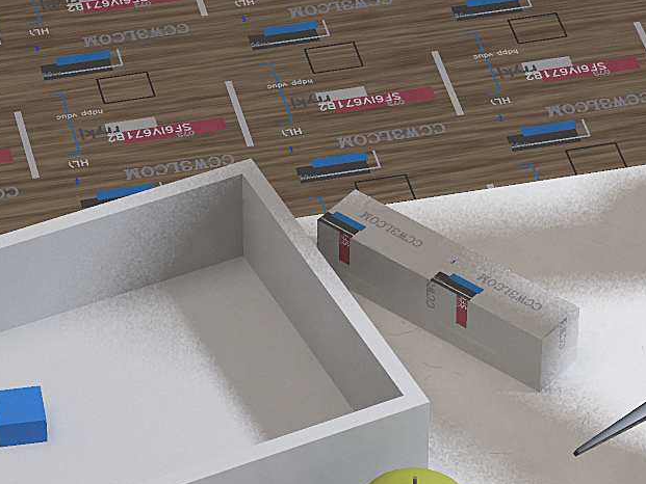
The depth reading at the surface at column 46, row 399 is 2.62 m.
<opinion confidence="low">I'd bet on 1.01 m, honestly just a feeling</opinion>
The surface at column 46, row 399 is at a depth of 2.62 m.
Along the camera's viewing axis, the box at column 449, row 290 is 2.64 m out.
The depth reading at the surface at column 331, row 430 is 2.5 m.
